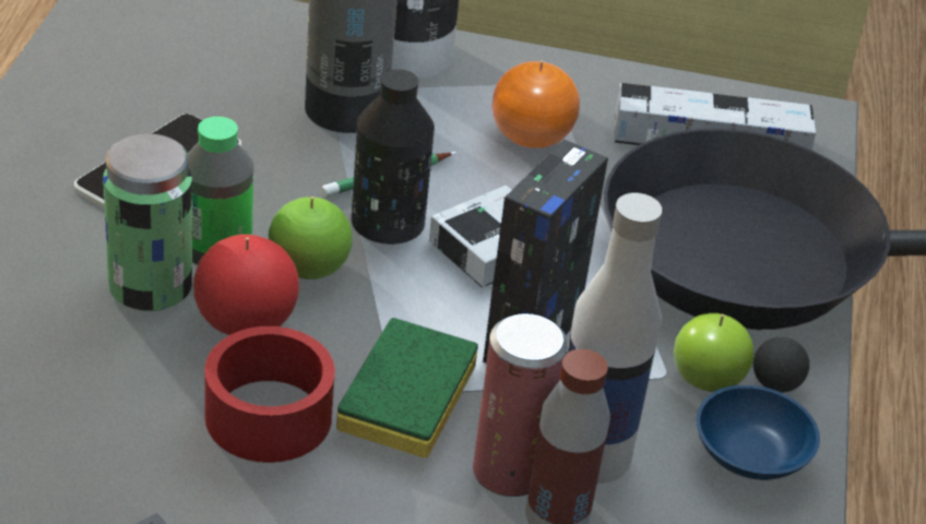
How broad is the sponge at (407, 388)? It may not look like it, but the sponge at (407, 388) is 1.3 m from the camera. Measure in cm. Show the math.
Distance from the camera ≈ 130.0 cm (your figure)
Endpoints: (363, 364), (451, 409)
Apparent size = √((451 − 363)² + (409 − 364)²) = 99 px
Focal length ≈ 1790 px
Actual size = distance from the camera × apparent size ÷ focal length = 130.0 × 99 ÷ 1790 = 7.2 cm
